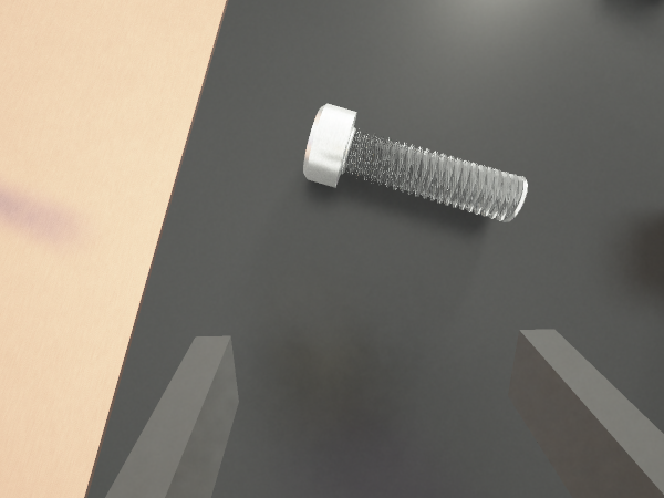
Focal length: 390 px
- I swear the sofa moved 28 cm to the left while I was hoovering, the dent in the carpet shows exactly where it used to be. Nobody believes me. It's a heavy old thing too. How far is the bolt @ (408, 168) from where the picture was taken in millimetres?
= 150
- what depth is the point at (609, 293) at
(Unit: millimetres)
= 168
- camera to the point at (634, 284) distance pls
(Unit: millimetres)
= 170
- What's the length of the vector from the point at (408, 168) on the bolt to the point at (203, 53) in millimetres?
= 871
